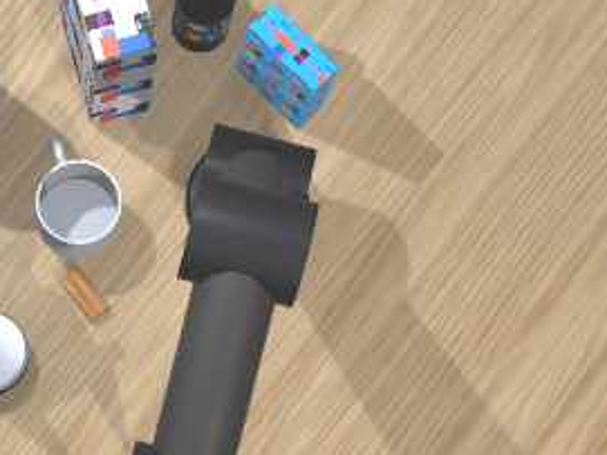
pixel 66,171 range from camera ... 2.65 m.
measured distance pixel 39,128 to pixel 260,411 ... 0.37 m.
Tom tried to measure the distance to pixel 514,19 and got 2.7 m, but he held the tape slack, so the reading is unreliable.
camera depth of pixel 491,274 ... 2.73 m.
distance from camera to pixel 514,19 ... 2.78 m.
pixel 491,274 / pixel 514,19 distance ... 0.27 m.
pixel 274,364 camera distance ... 2.69 m.
